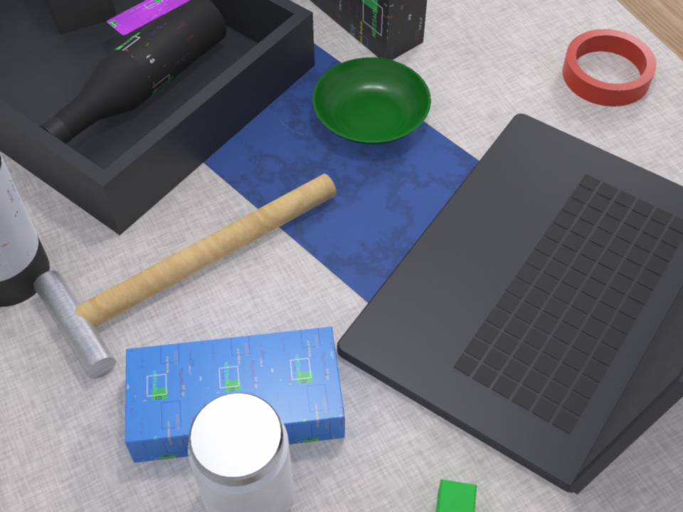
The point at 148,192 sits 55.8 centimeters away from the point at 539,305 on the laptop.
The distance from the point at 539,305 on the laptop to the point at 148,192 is 55.8 centimeters.
